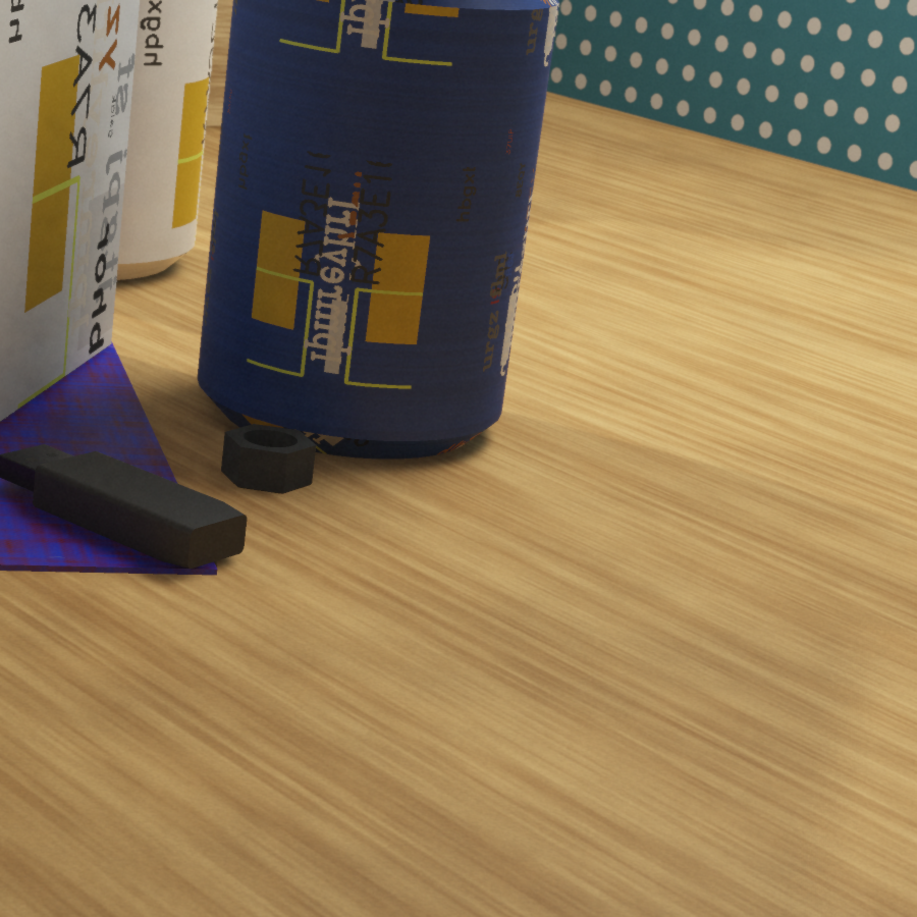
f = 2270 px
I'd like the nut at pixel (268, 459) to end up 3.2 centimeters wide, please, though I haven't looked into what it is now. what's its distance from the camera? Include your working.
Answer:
Physical size ≈ 1.8 cm
Edge pixels: (224, 452), (313, 465)
Size in the image = sqrt((313 - 224)^2 + (465 - 452)^2) = 90 px
Depth = focal length * physical size / size in the image = 2270 * 1.8 / 90 = 45.4 cm
